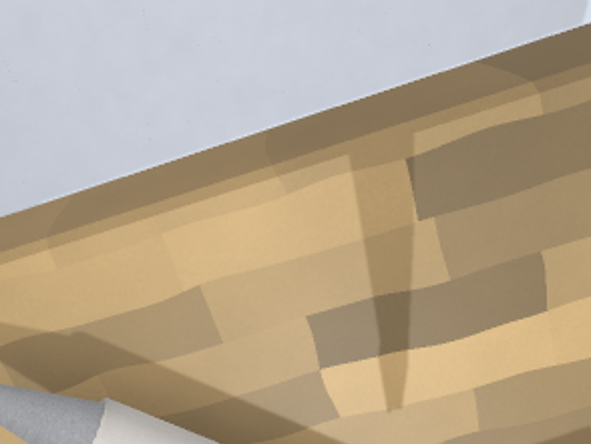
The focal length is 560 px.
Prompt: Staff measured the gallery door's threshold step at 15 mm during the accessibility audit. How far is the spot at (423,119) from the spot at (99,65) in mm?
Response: 818 mm

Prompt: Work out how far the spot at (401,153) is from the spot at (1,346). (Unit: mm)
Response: 99 mm

